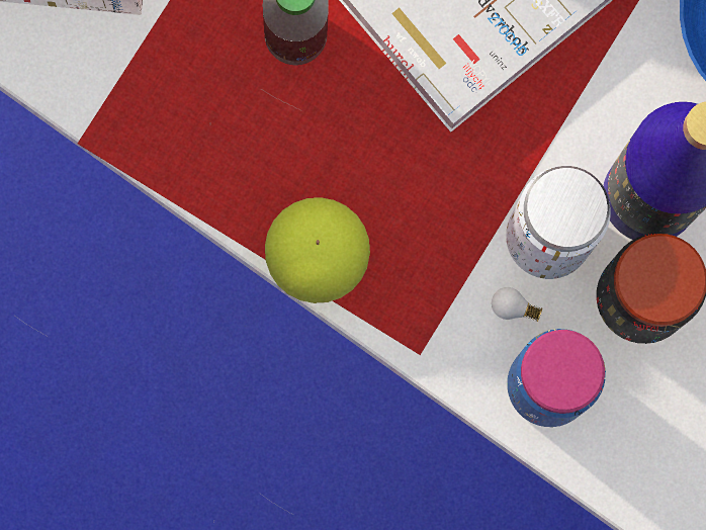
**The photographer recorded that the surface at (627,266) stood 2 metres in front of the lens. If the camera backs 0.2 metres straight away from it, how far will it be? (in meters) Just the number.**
2.2

